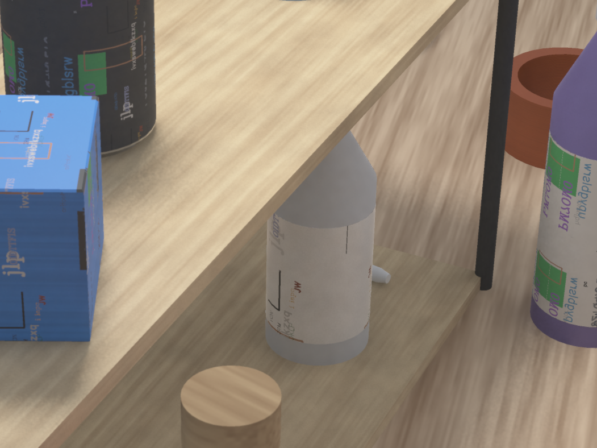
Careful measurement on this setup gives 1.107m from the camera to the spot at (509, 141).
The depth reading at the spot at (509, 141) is 1.107m.
